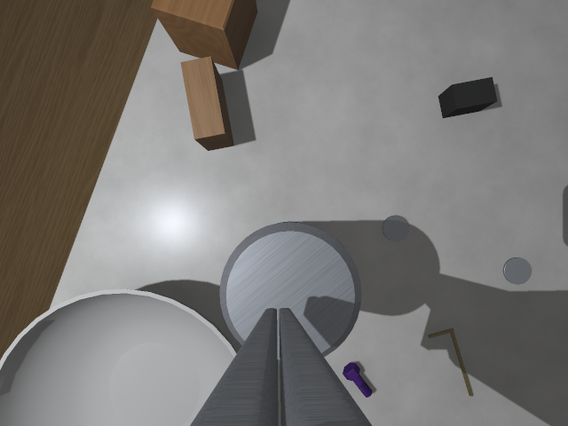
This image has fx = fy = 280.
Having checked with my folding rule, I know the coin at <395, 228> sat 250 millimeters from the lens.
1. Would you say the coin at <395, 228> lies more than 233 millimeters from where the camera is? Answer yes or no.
yes
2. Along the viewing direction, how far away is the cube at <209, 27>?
206 millimeters
